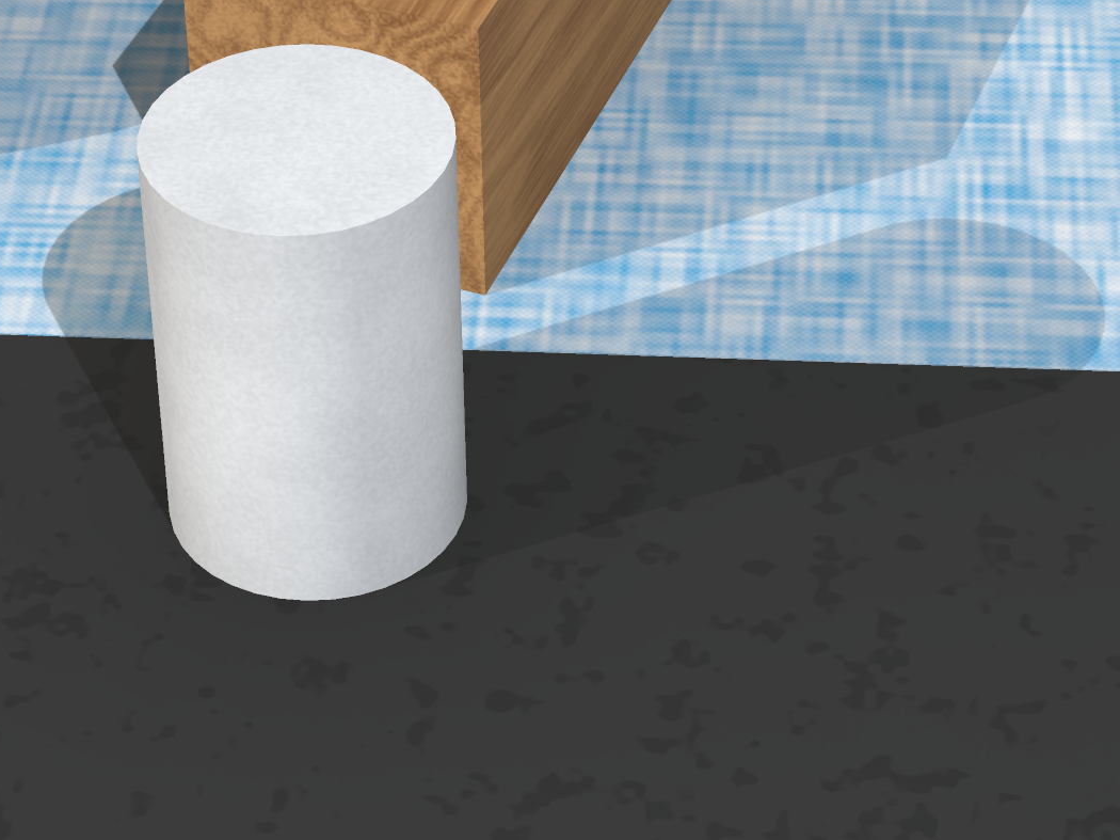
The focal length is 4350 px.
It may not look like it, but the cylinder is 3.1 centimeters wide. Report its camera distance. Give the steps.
True span = 3.1 cm, as given
Endpoints: (153, 329), (461, 315)
Span in the image = √((461 - 153)² + (329 - 315)²) = 308 px
Depth = focal length × true span / span in the image = 4350 × 3.1 / 308 = 43.8 cm
